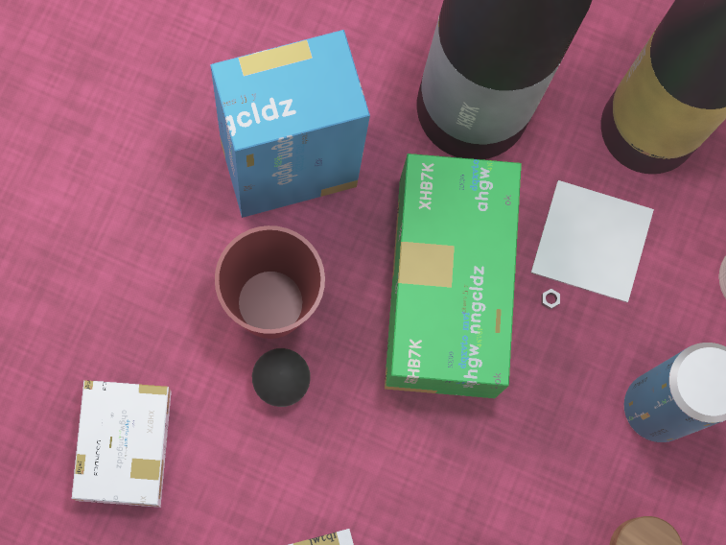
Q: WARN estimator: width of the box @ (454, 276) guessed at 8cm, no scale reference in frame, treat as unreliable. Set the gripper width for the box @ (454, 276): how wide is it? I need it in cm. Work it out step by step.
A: Depth: about 100.7 cm
Edges: (393, 271), (514, 280)
Size in the image = sqrt((514 - 393)^2 + (280 - 271)^2) = 121 px
Focal length: about 1420 px
True size = depth * size in the image / focal length = 100.7 * 121 / 1420 = 8.6 cm
